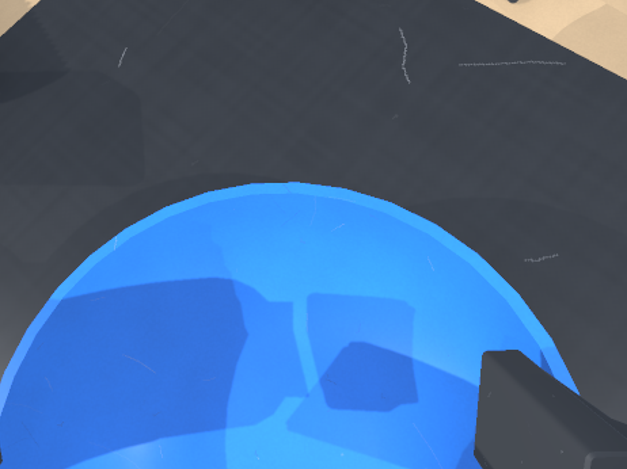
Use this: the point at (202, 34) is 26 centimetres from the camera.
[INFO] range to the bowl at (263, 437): 18 centimetres
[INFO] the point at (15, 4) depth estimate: 28 centimetres
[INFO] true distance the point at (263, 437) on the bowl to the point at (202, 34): 20 centimetres
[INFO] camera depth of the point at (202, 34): 26 centimetres
